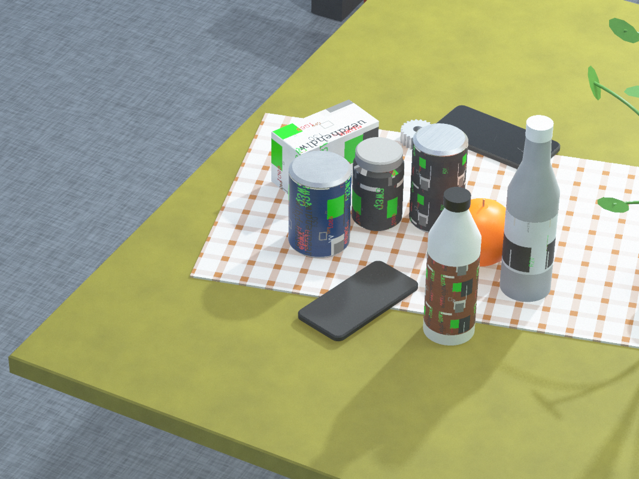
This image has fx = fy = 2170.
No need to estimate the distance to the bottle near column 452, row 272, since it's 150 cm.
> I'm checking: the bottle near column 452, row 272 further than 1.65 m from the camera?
no
